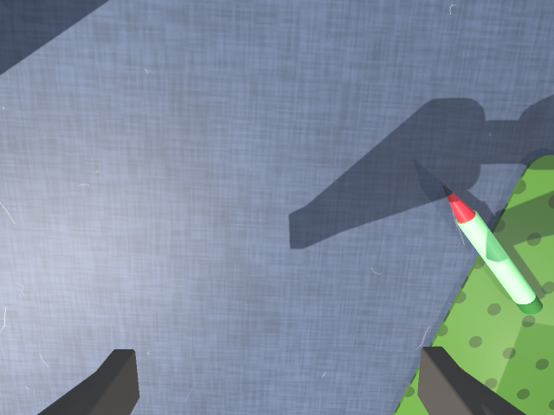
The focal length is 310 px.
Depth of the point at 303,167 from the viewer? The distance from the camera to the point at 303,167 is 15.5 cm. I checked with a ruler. 15.5 cm
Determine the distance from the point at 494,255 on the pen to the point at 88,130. approx. 20.9 cm
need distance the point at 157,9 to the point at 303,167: approx. 9.8 cm
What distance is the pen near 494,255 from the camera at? approx. 15.3 cm
